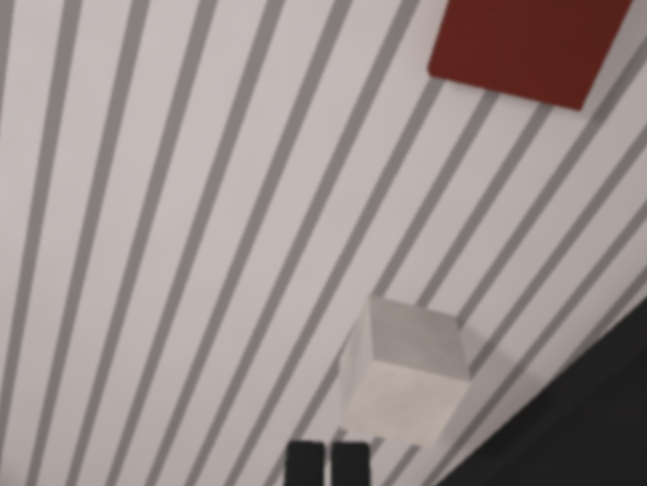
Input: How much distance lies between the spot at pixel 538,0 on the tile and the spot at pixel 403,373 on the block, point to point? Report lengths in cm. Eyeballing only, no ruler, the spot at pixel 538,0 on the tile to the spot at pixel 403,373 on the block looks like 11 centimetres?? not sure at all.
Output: Approximately 14.6 centimetres.
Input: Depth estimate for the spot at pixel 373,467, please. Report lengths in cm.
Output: About 35.6 centimetres.
